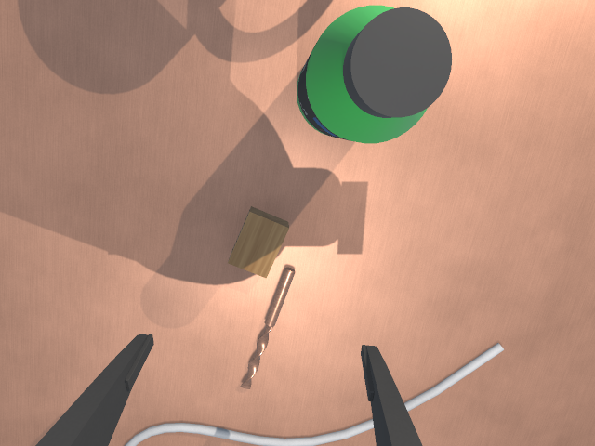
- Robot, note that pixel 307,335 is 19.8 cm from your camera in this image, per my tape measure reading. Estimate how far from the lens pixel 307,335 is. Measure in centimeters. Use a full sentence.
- The camera sees pixel 307,335 at a depth of 19.8 cm.
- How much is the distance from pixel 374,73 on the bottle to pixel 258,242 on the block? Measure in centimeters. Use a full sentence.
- A string stretched from pixel 374,73 on the bottle to pixel 258,242 on the block would measure 10.1 cm.
